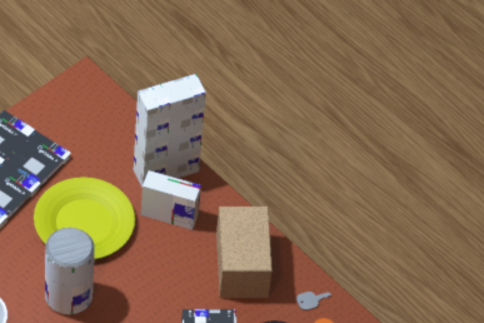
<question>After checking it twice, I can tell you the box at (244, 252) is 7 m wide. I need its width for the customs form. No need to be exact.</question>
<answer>That 7 m doesn't fit this picture. I'd estimate 7 cm.</answer>
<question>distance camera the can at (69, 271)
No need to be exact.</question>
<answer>384 cm</answer>
